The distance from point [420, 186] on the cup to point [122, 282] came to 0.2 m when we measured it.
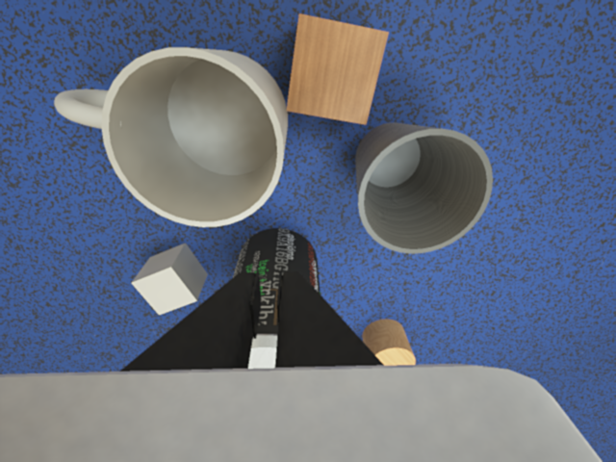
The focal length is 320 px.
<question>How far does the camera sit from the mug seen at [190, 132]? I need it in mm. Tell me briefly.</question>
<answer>The mug seen at [190, 132] sits 170 millimeters from the camera.</answer>
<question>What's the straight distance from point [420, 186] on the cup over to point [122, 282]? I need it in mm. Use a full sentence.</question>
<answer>The segment joining point [420, 186] on the cup and point [122, 282] has a length of 200 millimeters.</answer>
